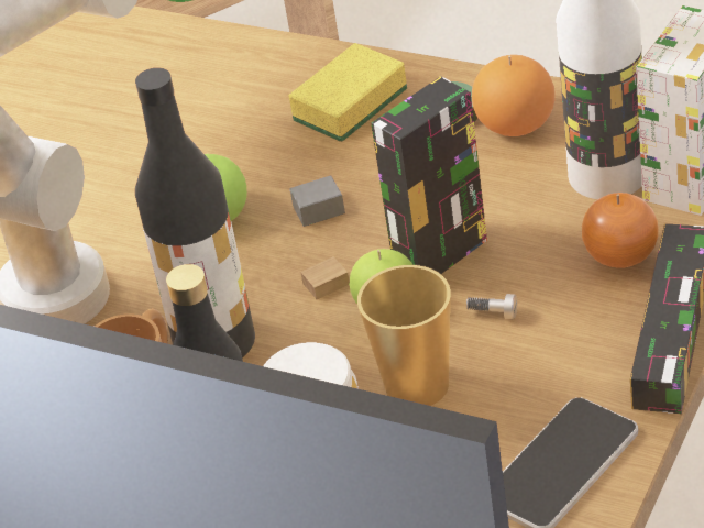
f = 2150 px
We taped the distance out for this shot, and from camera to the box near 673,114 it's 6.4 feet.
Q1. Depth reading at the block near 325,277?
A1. The camera is 6.5 feet from the block near 325,277.

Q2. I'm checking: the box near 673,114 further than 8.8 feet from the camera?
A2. No.

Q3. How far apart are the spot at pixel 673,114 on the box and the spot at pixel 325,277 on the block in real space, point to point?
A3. It comes to 1.2 feet.

